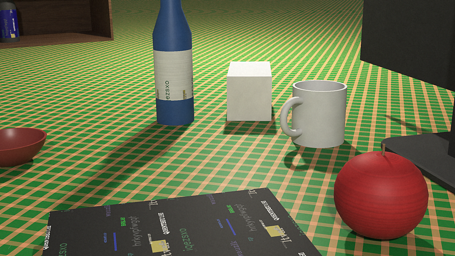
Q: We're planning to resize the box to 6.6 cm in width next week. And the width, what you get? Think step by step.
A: Depth: about 81.9 cm
Endpoints: (226, 91), (271, 91)
Span in the image = 271 - 226 = 45 px
Focal length: about 530 px
Real span = depth * span in the image / focal length = 81.9 * 45 / 530 = 7.0 cm
